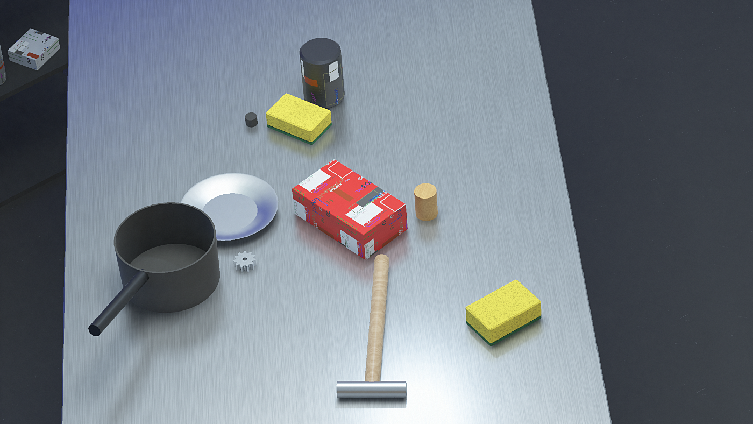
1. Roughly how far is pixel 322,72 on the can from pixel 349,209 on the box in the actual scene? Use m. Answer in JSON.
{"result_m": 0.33}
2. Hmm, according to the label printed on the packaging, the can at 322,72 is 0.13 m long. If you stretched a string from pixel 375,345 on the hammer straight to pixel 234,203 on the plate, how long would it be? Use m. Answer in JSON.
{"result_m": 0.46}
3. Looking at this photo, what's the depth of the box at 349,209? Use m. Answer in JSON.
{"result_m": 4.55}
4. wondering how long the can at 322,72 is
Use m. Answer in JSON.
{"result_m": 0.13}
